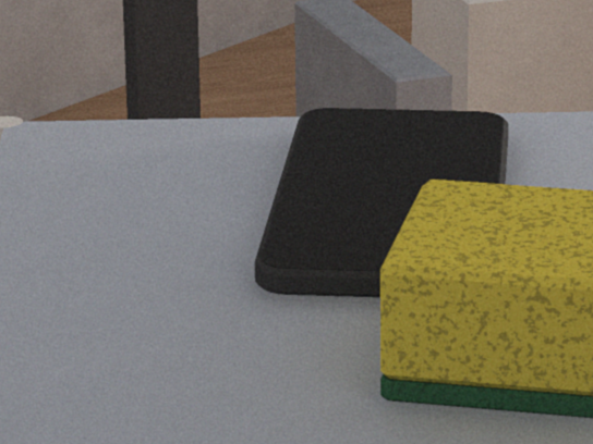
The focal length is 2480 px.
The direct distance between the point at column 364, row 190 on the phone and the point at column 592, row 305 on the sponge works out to 6.2 inches.
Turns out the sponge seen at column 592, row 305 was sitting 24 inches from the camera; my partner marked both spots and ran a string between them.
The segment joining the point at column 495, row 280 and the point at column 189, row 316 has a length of 4.2 inches.
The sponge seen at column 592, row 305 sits 24 inches from the camera.
